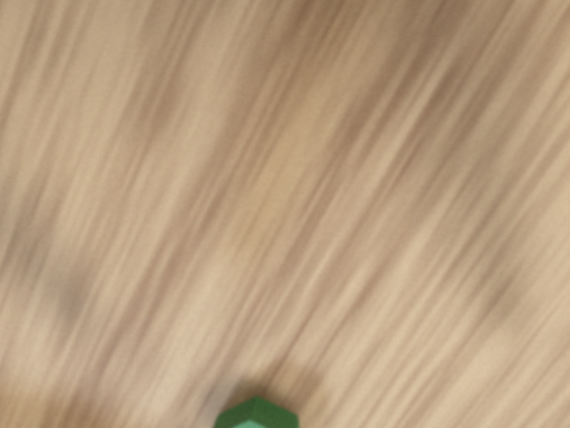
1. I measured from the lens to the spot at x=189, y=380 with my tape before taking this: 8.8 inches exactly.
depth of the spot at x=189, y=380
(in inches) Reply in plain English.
According to the information above, 8.8 inches.
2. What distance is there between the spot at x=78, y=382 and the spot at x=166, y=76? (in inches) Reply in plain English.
I get 3.9 inches.
